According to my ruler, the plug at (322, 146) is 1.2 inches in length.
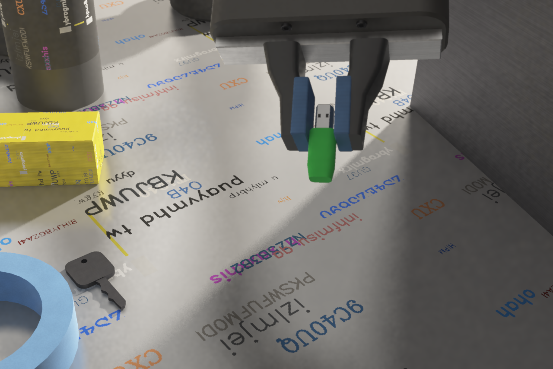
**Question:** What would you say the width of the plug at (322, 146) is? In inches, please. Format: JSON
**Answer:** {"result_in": 0.4}

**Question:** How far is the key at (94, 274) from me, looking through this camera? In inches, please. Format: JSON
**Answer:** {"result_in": 14.4}

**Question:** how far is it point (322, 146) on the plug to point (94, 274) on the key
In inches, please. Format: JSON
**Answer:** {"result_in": 6.6}

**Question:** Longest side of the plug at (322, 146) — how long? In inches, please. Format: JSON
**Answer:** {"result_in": 1.2}

